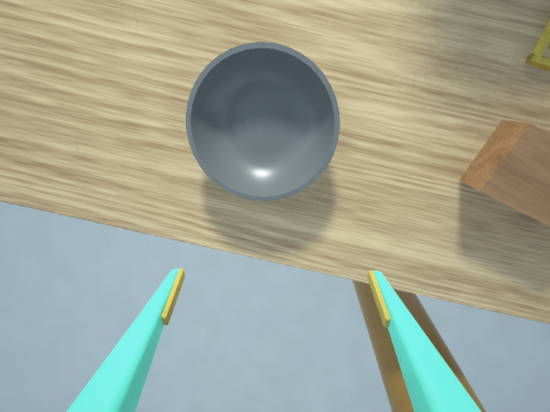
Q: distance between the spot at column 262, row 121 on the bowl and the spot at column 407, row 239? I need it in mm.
134 mm
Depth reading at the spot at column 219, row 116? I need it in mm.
201 mm
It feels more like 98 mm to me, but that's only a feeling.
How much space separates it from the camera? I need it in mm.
201 mm
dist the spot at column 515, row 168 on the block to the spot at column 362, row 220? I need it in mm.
94 mm
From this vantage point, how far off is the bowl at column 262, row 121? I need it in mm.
203 mm
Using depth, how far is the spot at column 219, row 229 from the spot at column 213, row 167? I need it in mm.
56 mm
